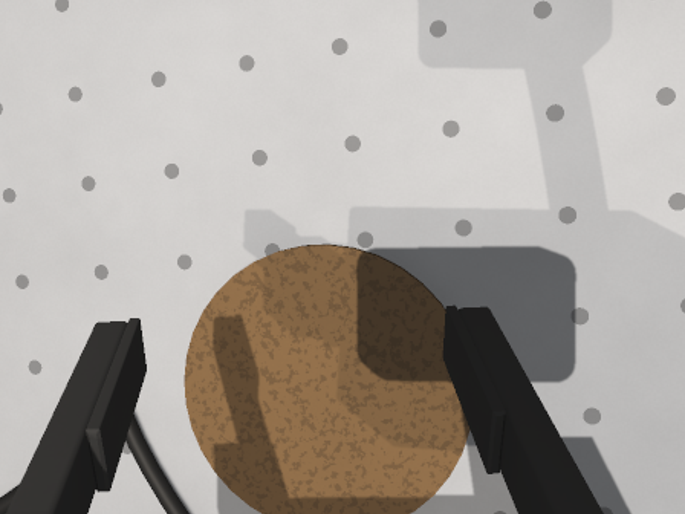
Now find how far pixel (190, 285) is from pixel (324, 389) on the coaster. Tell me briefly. About 5.9 cm apart.
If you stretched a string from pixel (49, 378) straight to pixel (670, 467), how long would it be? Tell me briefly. roughly 21.2 cm
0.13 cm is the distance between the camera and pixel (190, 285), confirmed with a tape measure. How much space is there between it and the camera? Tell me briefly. Roughly 24 cm. The 0.13 cm figure must have the wrong number or unit.
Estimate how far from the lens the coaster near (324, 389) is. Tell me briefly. The coaster near (324, 389) sits about 23.2 cm away.
